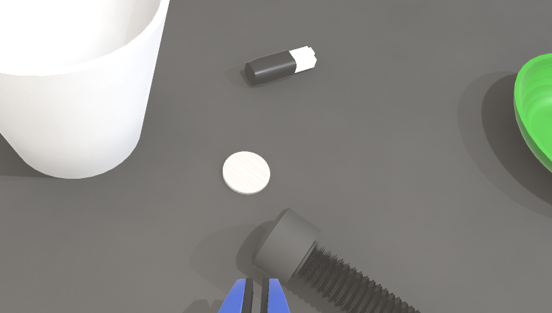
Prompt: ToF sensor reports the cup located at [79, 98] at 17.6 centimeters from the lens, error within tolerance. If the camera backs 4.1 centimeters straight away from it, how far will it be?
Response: 21.7 centimeters.

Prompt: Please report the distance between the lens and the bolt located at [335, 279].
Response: 21.3 centimeters.

